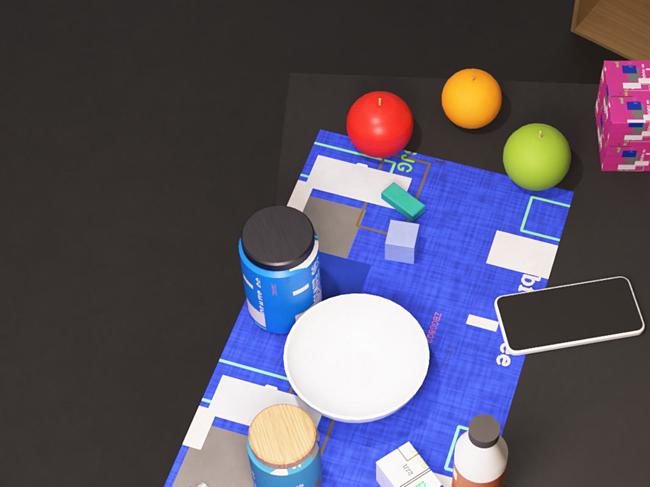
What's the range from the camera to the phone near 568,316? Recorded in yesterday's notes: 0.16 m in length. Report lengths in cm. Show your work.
Actual size ≈ 16.0 cm (given)
Endpoints: (500, 327), (637, 304)
Size in the image = √((637 − 500)² + (327 − 304)²) = 139 px
Focal length ≈ 1430 px
Distance from the camera = focal length × actual size / size in the image = 1430 × 16.0 / 139 = 164.6 cm
